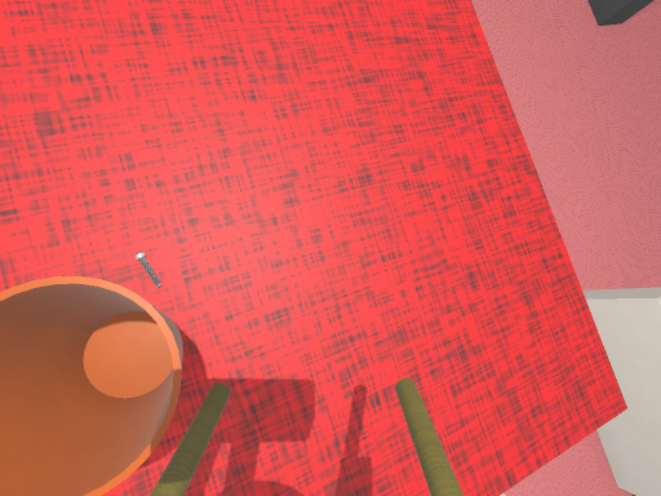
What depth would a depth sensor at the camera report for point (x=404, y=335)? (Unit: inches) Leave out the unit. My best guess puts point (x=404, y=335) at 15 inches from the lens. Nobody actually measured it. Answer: 11
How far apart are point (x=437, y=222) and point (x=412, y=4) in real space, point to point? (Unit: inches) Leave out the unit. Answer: 9
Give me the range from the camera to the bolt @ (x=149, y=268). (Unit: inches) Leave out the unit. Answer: 9
